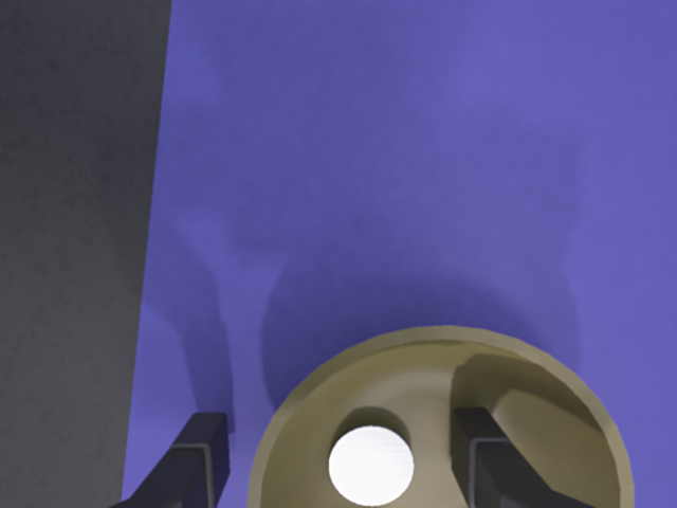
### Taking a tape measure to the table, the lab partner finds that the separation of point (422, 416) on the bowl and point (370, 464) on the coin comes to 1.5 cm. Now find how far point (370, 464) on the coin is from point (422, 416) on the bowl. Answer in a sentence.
The direct distance between point (422, 416) on the bowl and point (370, 464) on the coin works out to 1.5 cm.

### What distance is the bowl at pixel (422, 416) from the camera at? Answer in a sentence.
Measured from the camera, the bowl at pixel (422, 416) is 8.3 cm away.

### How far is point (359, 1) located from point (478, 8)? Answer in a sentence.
As the crow flies, point (359, 1) to point (478, 8) is 2.4 cm.

